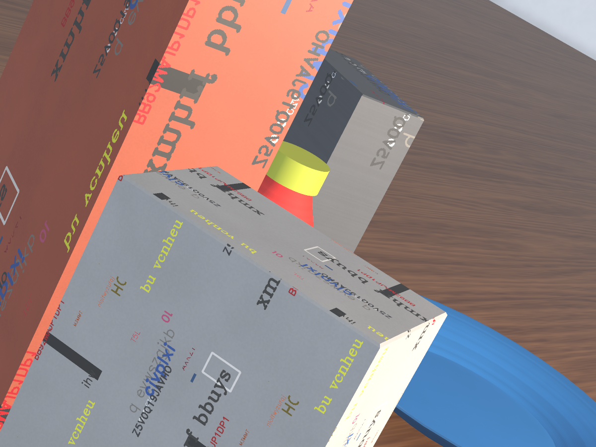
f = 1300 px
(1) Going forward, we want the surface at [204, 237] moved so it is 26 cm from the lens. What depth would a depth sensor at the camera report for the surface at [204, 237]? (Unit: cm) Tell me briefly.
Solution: In camera coordinates, the surface at [204, 237] has a depth of 38.5 centimetres.
